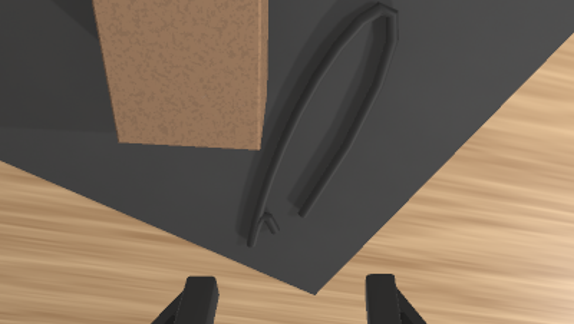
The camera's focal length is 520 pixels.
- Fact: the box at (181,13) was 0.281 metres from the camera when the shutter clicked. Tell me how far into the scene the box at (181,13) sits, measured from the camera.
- 0.281 metres
